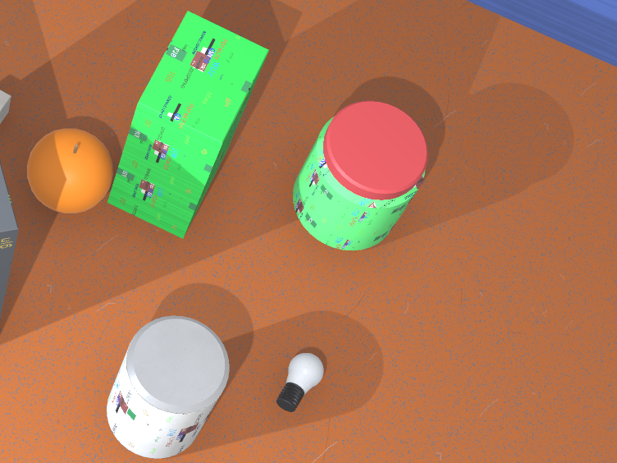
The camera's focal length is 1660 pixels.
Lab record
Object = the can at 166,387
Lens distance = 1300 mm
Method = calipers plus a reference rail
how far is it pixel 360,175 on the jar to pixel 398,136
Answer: 56 mm.
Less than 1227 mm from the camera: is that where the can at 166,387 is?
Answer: Nope.
